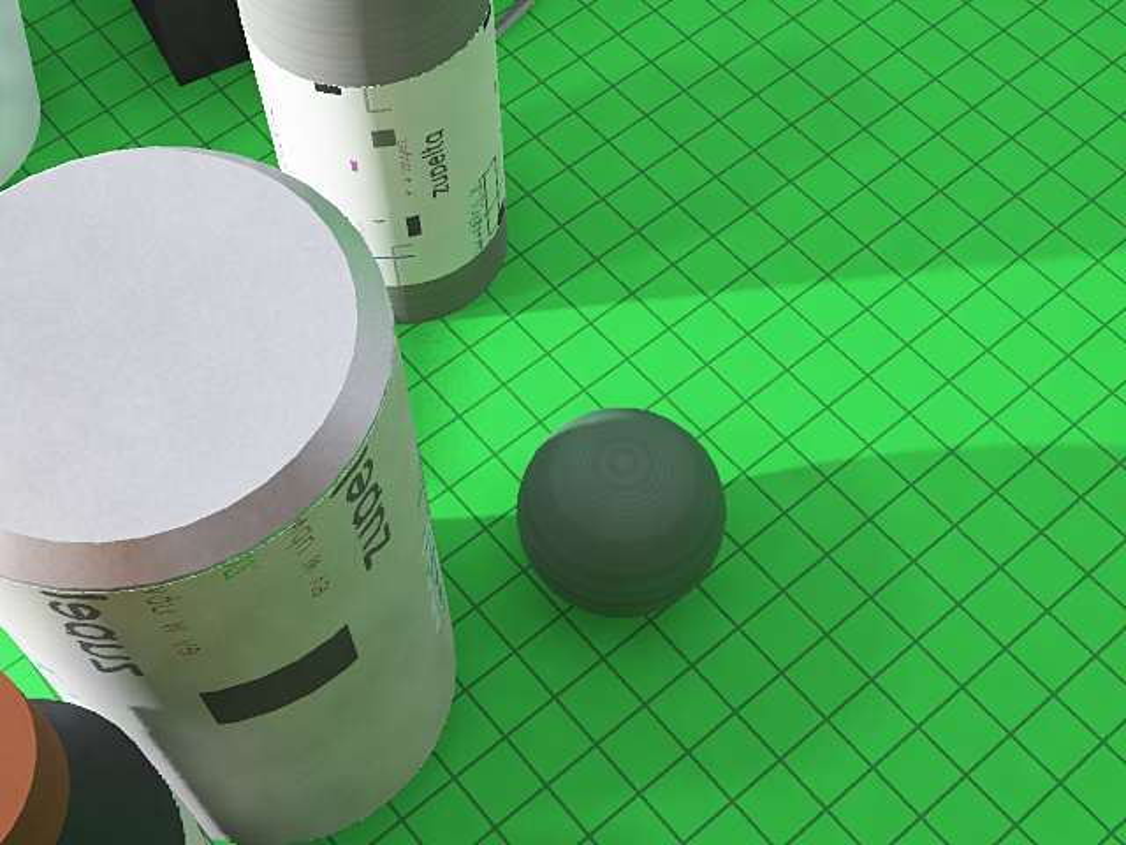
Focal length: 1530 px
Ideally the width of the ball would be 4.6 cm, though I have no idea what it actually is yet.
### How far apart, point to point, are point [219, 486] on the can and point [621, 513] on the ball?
~10.5 cm

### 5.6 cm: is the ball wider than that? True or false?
false

